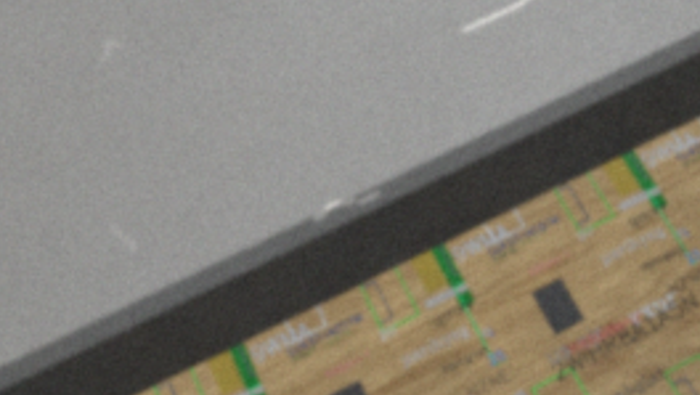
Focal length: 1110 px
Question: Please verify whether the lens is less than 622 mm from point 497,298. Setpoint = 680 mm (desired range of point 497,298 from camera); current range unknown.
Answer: no

